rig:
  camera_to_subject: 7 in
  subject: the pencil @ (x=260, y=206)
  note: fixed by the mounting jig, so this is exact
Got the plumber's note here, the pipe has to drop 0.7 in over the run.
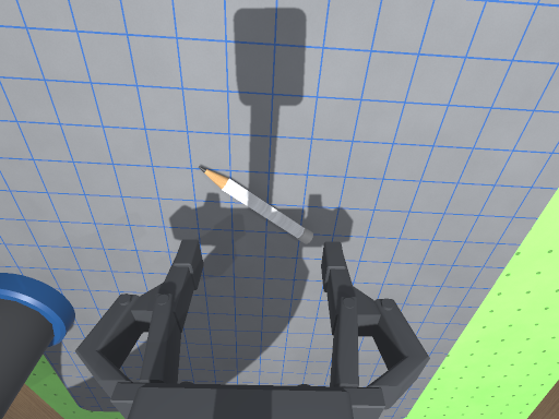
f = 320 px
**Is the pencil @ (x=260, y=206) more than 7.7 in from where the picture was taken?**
nope

